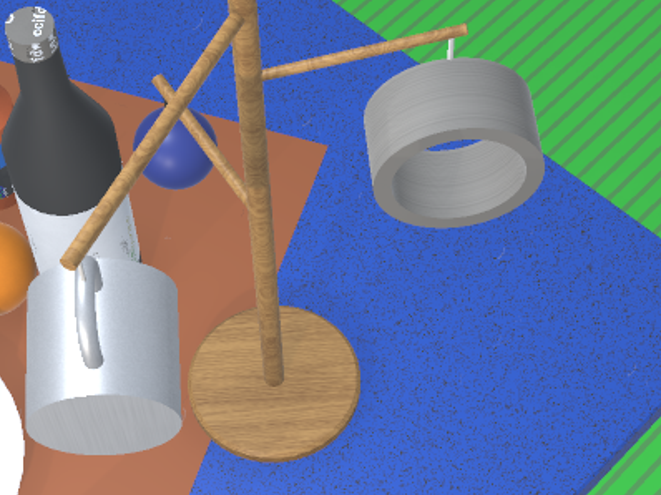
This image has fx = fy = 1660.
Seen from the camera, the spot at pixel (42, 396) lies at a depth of 817 mm.
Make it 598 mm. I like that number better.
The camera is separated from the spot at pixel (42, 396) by 817 mm.
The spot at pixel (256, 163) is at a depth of 966 mm.
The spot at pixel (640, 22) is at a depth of 2415 mm.
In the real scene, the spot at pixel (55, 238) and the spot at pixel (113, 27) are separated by 313 mm, point to point.
